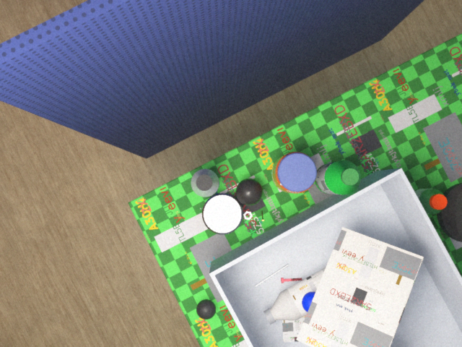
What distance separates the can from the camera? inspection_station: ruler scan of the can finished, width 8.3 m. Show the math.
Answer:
8.3 m can't be right, so I'll go by the picture.
Real size ≈ 8.3 cm
Opposite edges: (202, 213), (242, 213)
Size in the image = 242 − 202 = 40 px
Focal length ≈ 570 px
Depth = focal length × real size ÷ size in the image = 570 × 8.3 ÷ 40 = 118.3 cm
